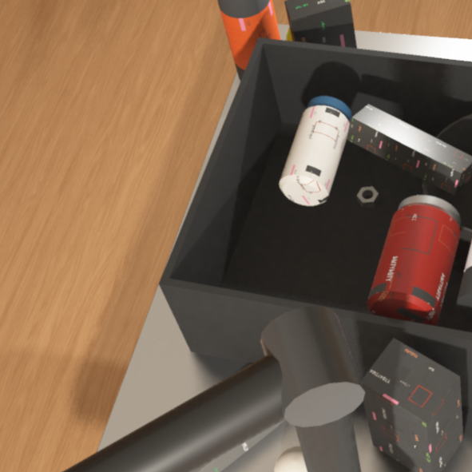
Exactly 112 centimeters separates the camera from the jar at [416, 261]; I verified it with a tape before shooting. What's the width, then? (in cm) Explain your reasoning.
Depth = 112.0 cm, as given
Opposite edges: (383, 250), (451, 268)
Size in pixels = √((451 - 383)² + (268 - 250)²) = 70 px
Focal length ≈ 1110 px
Real size = depth × size in pixels / focal length = 112.0 × 70 / 1110 = 7.1 cm
